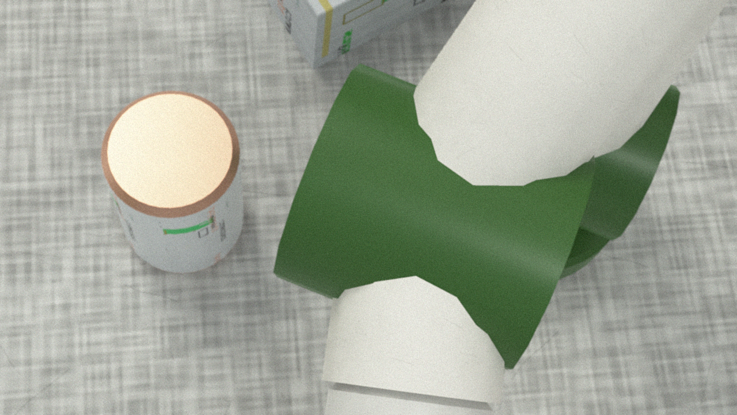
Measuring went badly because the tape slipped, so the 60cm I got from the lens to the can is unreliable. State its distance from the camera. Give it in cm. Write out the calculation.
Physical size: about 7.1 cm
Edges: (114, 202), (240, 160)
Size in the image = sqrt((240 - 114)^2 + (202 - 160)^2) = 133 px
Focal length: about 1140 px
Distance = focal length * physical size / size in the image = 1140 * 7.1 / 133 = 60.9 cm
